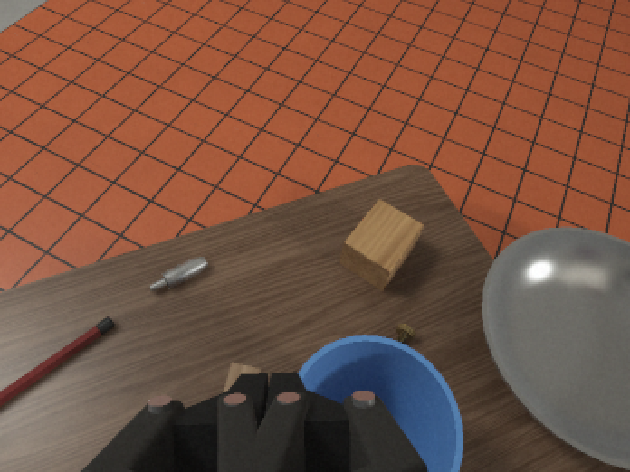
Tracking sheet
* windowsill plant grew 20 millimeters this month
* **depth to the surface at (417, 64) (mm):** 484
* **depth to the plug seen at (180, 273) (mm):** 340
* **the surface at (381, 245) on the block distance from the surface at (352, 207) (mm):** 59
